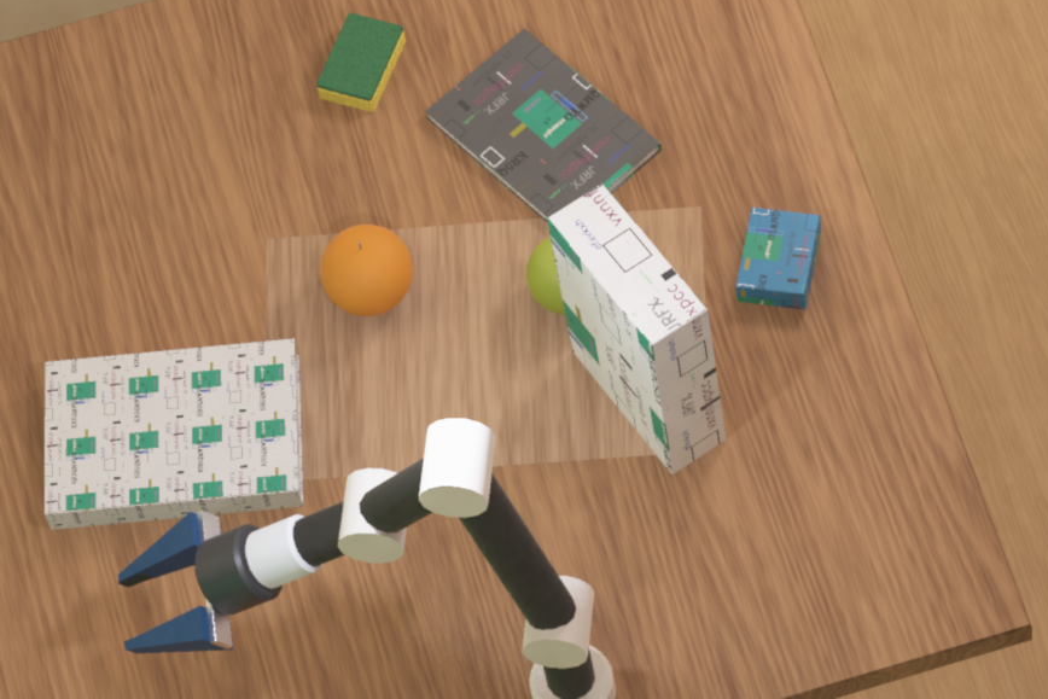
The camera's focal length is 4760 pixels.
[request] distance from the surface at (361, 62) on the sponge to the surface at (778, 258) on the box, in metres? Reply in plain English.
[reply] Straight-line distance, the surface at (361, 62) on the sponge to the surface at (778, 258) on the box: 0.45 m.
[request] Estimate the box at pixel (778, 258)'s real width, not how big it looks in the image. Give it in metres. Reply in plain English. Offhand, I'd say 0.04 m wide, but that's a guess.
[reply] Measured across, the box at pixel (778, 258) comes to 0.07 m.
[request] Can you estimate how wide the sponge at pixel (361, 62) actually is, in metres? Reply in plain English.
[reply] The true width of the sponge at pixel (361, 62) is 0.06 m.
